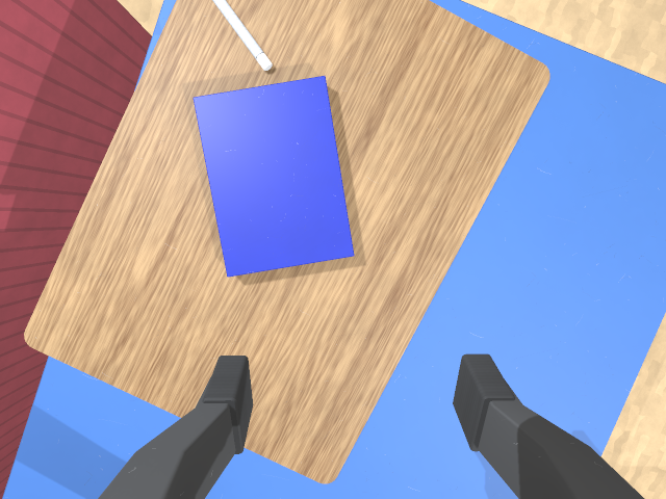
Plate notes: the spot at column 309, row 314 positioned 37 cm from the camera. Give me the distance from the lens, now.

37 cm

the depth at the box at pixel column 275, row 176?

33.5 cm

